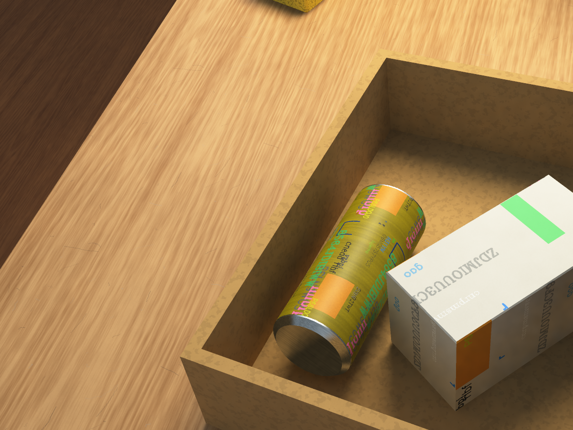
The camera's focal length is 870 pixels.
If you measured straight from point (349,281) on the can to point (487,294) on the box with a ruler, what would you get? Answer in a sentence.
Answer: The distance is about 86 mm.
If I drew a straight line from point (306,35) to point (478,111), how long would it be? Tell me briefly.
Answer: About 227 mm, straight-line.
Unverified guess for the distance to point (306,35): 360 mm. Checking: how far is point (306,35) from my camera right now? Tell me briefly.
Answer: Maybe 818 mm.
